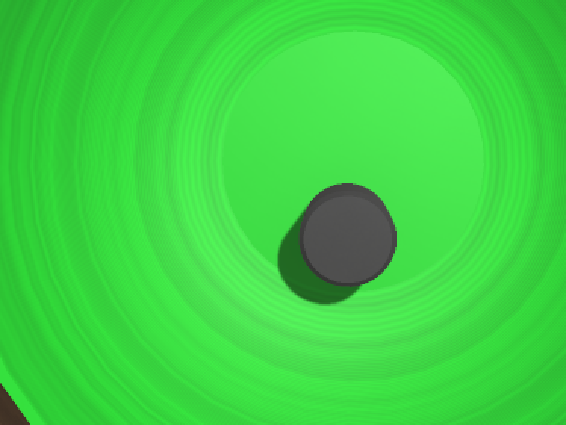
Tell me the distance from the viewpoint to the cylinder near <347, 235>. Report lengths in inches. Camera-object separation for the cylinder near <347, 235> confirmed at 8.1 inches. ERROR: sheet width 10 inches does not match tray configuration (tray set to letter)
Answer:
8.1 inches.
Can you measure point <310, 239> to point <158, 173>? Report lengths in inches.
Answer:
1.9 inches.
